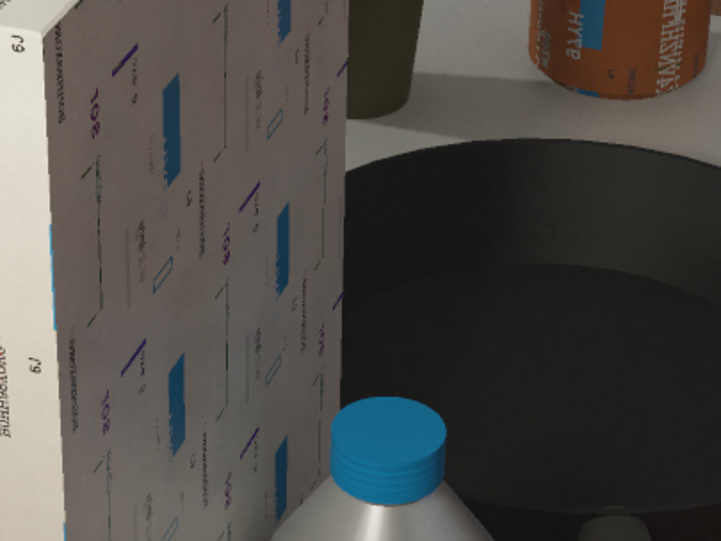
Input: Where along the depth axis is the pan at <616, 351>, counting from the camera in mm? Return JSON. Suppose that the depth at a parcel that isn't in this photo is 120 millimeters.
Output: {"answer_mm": 952}
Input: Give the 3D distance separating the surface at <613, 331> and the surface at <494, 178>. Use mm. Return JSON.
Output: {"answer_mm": 82}
